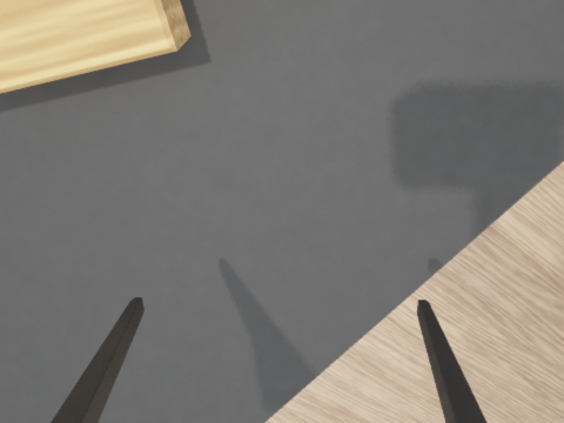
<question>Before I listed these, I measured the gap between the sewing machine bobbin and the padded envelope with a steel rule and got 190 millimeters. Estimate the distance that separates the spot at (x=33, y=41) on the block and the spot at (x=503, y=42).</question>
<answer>The distance is about 118 millimeters.</answer>
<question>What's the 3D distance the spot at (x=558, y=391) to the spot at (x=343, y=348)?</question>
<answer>About 1519 millimeters.</answer>
